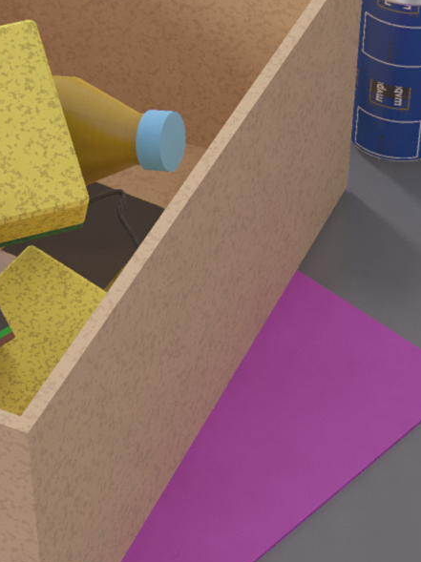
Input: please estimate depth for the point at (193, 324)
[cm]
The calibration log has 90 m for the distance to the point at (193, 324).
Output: I think there's been a mix-up: it looks like 89.5 cm, not 90 m.
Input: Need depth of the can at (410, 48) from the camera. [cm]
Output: About 105.5 cm.
